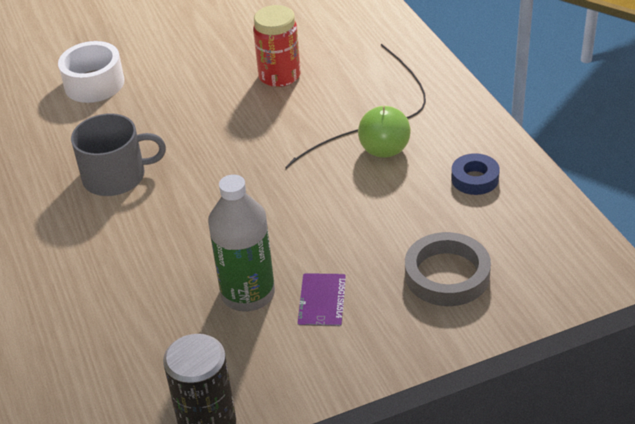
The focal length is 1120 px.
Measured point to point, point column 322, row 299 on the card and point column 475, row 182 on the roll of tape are 0.28 m apart.
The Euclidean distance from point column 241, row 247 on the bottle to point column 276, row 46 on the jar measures 0.45 m.
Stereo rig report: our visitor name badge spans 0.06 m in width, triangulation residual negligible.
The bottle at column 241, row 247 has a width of 0.07 m.
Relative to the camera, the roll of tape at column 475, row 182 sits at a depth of 1.49 m.
